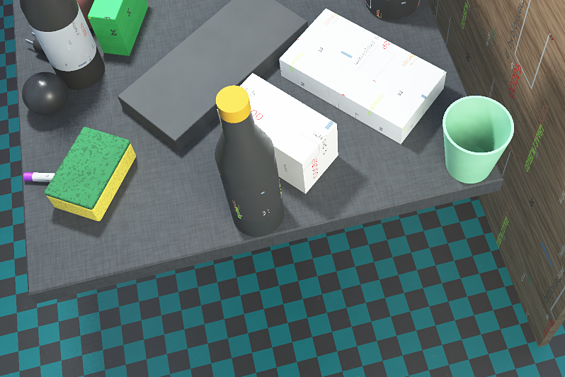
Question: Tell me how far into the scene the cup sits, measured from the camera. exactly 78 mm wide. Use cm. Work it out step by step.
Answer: Physical size ≈ 7.8 cm (given)
Opposite edges: (444, 141), (512, 136)
Apparent size = √((512 - 444)² + (141 - 136)²) = 68 px
Focal length ≈ 780 px
Distance from the camera = focal length × physical size / apparent size = 780 × 7.8 / 68 = 89.5 cm
